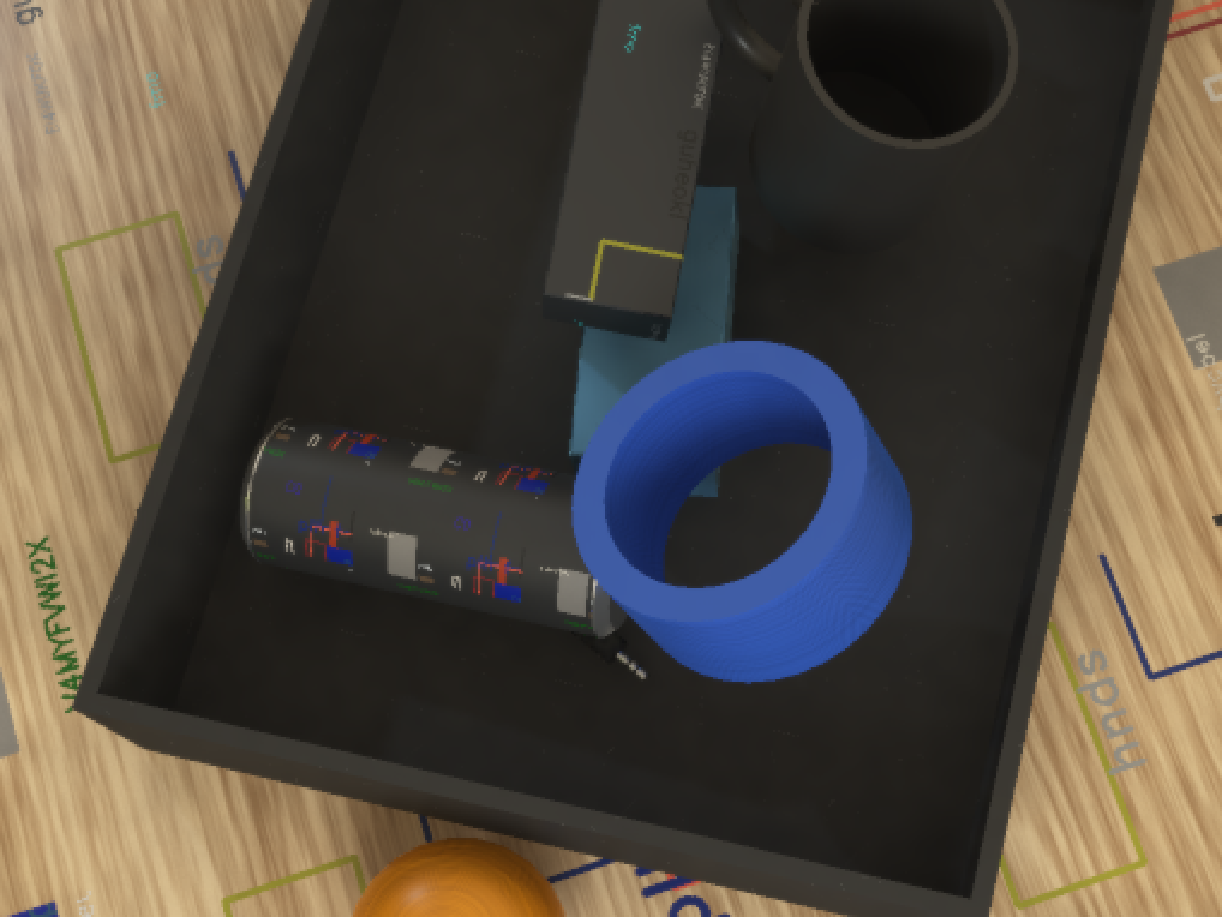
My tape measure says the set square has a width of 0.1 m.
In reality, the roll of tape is 0.11 m wide.
